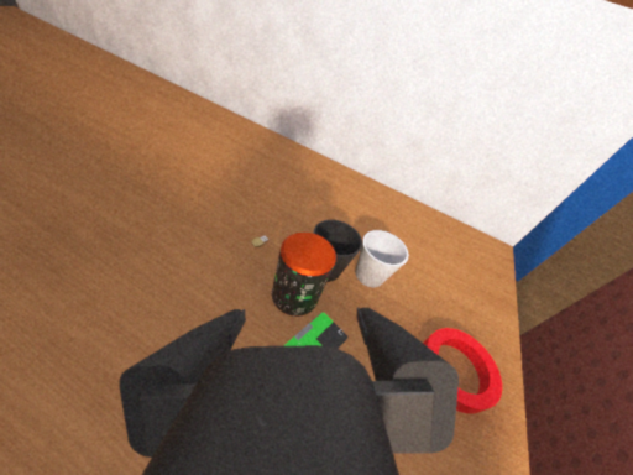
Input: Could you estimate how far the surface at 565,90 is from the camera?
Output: approx. 50 cm
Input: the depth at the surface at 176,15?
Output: approx. 76.7 cm
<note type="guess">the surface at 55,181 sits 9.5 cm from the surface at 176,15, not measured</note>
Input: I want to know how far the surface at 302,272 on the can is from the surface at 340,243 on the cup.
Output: approx. 15.9 cm
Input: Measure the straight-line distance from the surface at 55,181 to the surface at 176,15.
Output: approx. 59.4 cm
